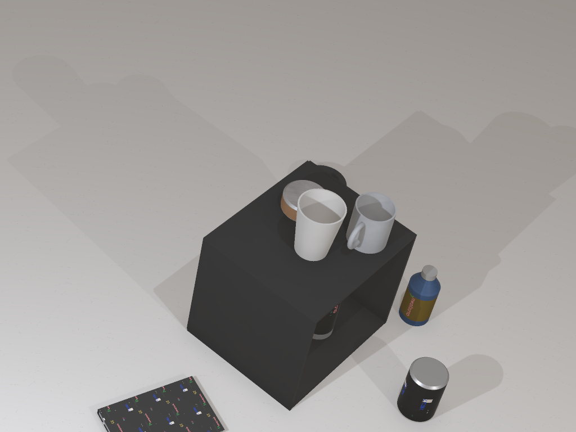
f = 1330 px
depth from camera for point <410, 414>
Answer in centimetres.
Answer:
Depth: 247 cm.
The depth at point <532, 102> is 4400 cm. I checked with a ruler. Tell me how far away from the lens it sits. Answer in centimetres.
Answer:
Roughly 320 cm. The 4400 cm figure must have the wrong number or unit.
